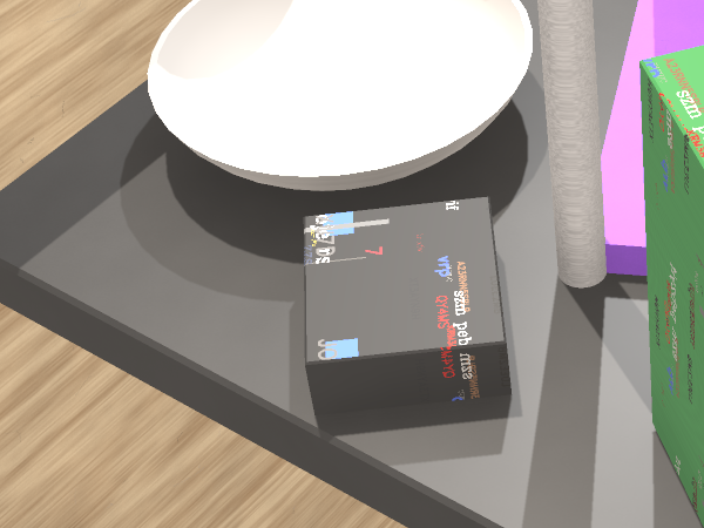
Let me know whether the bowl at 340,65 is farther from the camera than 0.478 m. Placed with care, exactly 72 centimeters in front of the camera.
Yes
